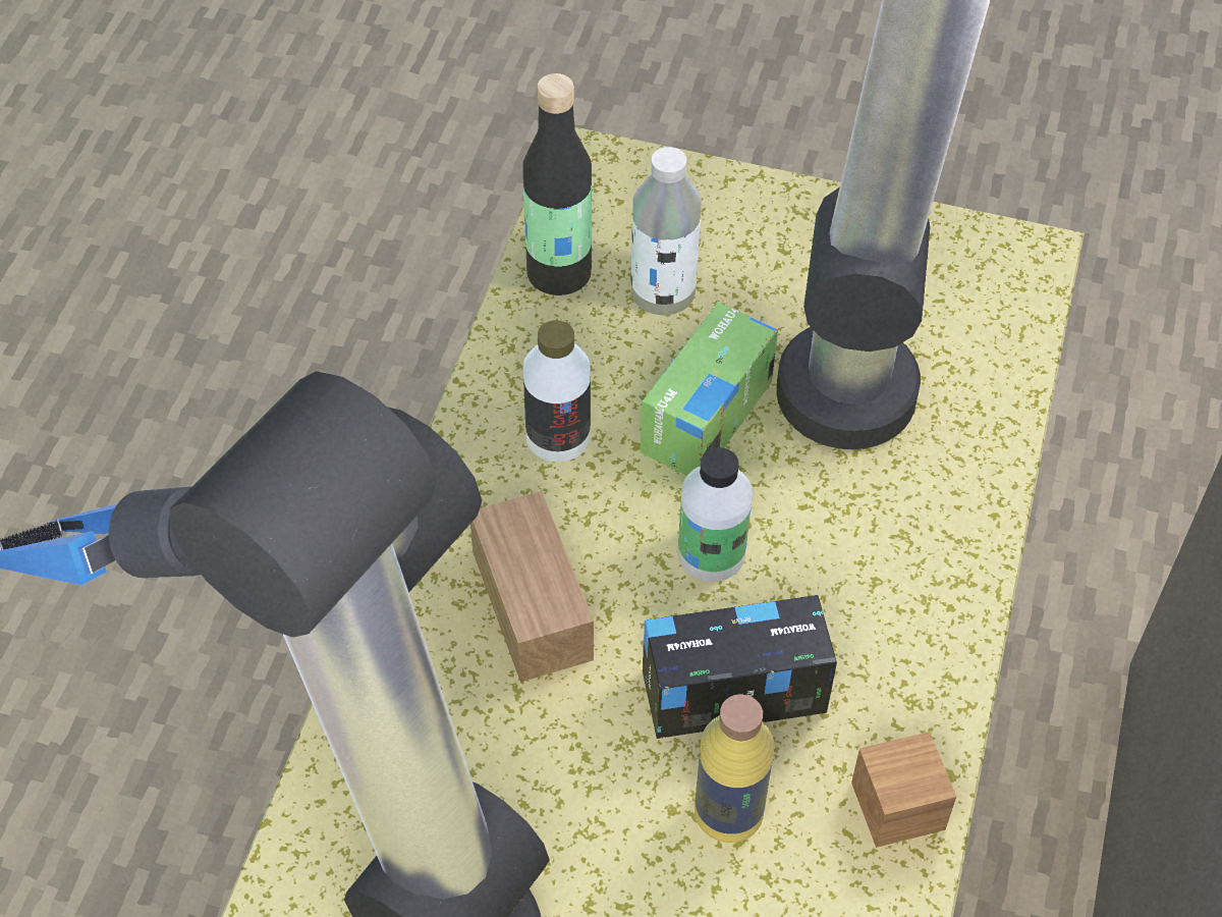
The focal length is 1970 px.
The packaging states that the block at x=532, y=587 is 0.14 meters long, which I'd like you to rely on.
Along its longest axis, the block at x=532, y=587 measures 0.14 meters.
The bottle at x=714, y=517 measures 0.05 meters across.
